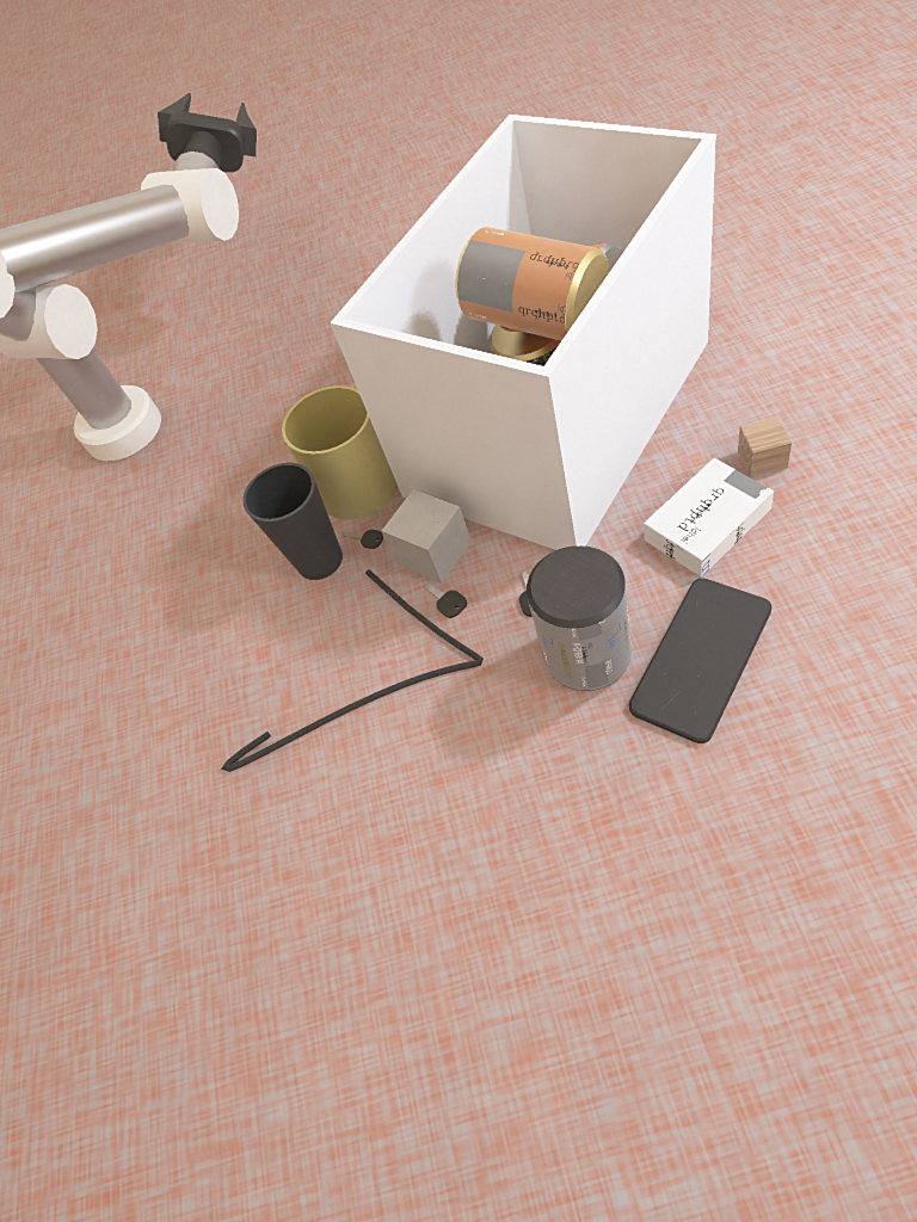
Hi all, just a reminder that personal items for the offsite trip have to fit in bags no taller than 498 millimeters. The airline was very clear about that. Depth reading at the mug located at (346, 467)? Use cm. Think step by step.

Physical size ≈ 13.0 cm
Edge pixels: (312, 393), (363, 516)
Size in pixels = √((363 - 312)² + (516 - 393)²) = 133 px
Focal length ≈ 850 px
Depth = focal length · physical size / size in pixels = 850 · 13.0 / 133 = 83.1 cm
